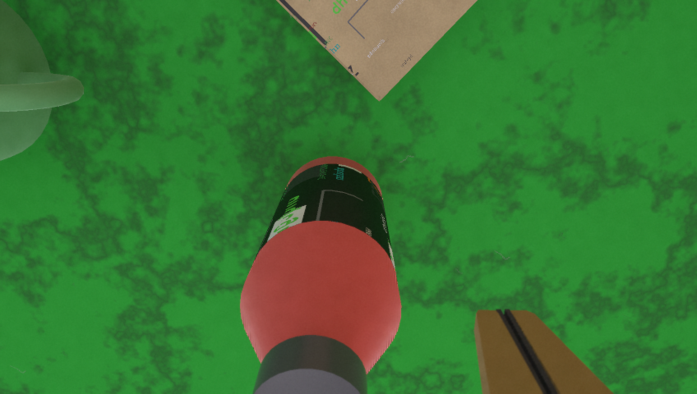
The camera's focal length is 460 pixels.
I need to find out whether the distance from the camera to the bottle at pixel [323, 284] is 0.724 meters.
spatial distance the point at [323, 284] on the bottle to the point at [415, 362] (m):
0.182
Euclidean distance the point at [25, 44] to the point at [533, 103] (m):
0.251
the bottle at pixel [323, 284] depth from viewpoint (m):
0.136
